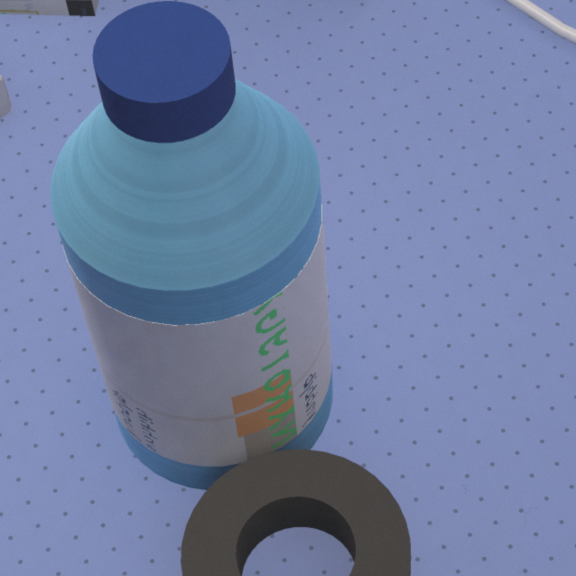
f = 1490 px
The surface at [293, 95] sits 51.1 cm from the camera.
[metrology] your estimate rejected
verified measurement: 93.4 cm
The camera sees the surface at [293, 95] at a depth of 93.4 cm.
